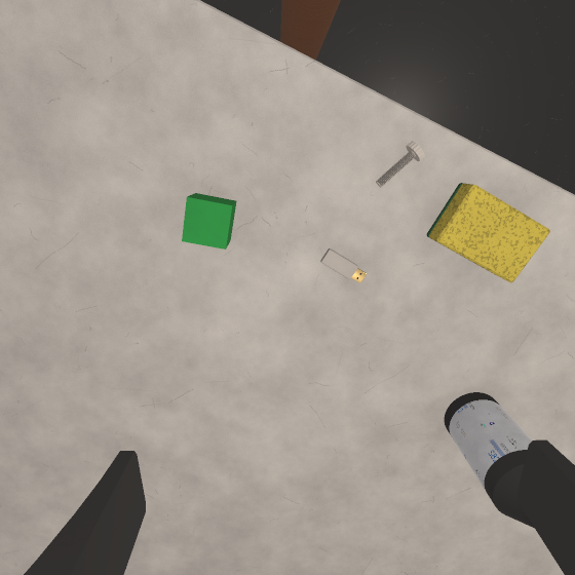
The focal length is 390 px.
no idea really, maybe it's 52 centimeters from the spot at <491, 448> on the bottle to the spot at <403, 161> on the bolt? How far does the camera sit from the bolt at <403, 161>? 35.9 centimeters
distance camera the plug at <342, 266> 39.4 centimeters
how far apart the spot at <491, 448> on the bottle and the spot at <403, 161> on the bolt 29.1 centimeters
